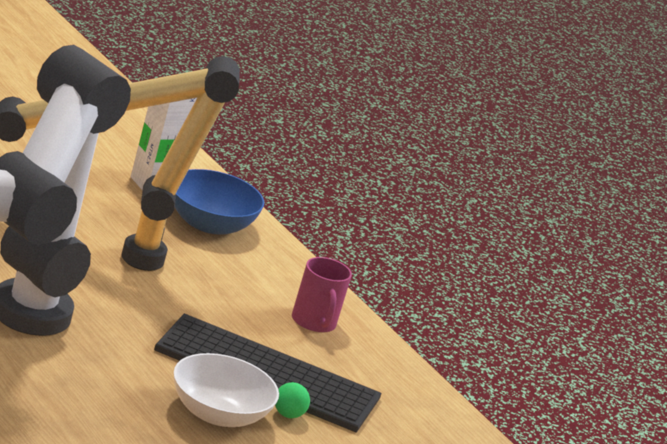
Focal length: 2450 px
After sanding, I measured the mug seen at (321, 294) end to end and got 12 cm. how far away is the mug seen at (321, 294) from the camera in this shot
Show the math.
True size = 12.0 cm (your figure)
Edges: (310, 330), (332, 259)
Apparent size = sqrt((332 - 310)**2 + (330 - 259)**2) = 74 px
Depth = focal length * true size / apparent size = 2450 * 12.0 / 74 = 397.3 cm
